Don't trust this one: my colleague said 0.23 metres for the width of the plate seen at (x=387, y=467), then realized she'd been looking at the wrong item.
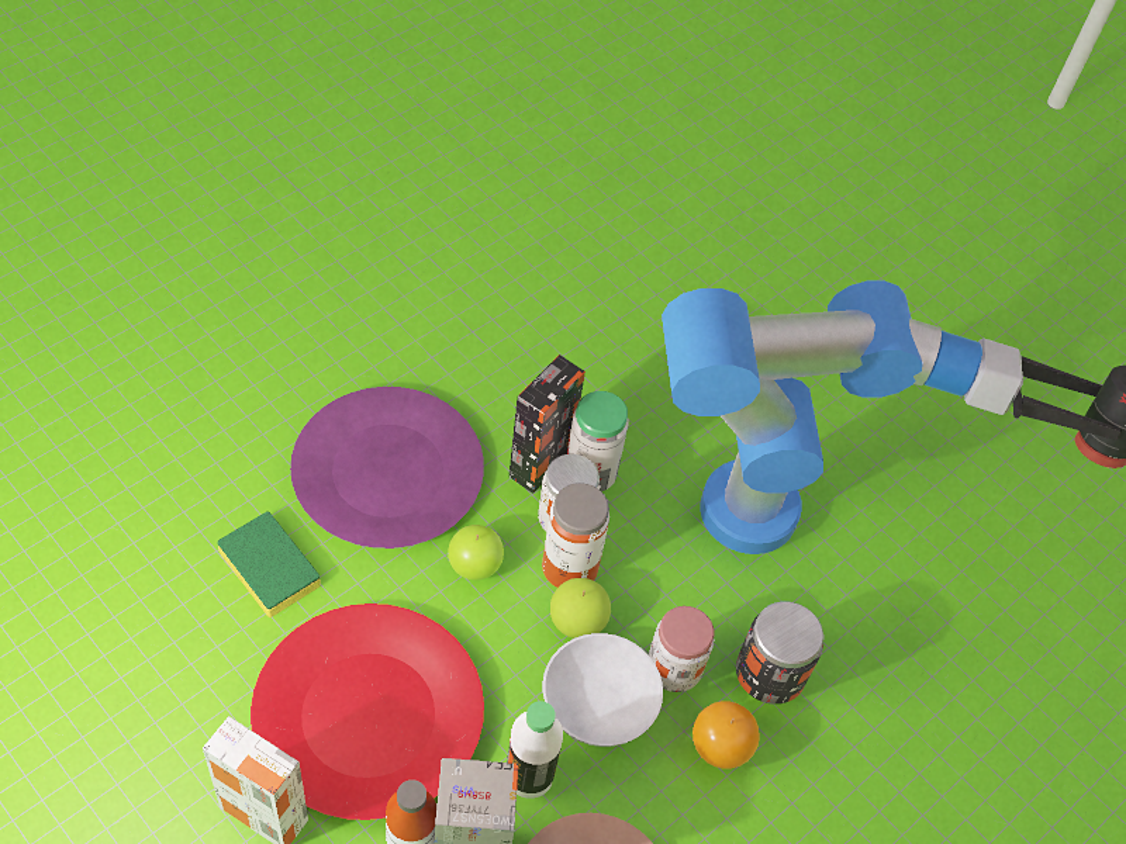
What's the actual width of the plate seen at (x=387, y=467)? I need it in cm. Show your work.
Distance from the camera ≈ 188.5 cm
Edge pixels: (290, 467), (483, 467)
Apparent size = 483 - 290 = 193 px
Focal length ≈ 1480 px
Actual size = distance from the camera * apparent size / focal length = 188.5 * 193 / 1480 = 24.6 cm
